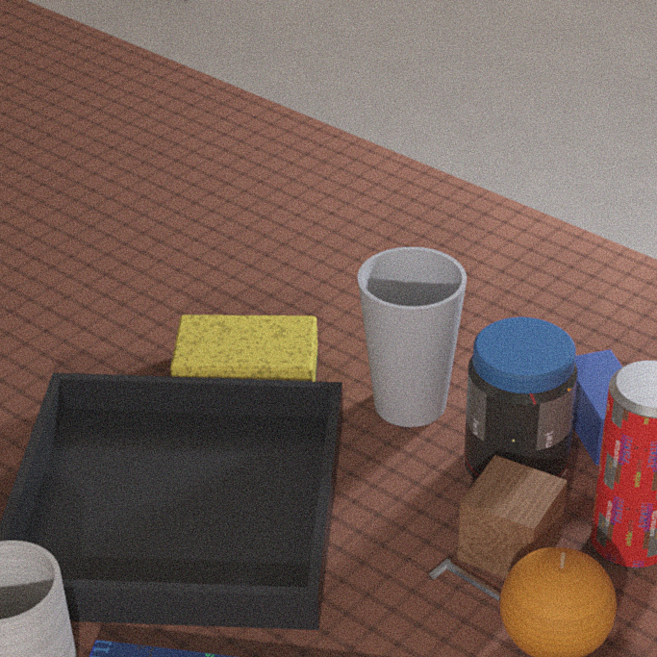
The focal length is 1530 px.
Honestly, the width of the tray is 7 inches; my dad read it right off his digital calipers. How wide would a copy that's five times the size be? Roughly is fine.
35 inches
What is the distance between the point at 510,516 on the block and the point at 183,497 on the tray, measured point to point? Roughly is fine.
8 inches
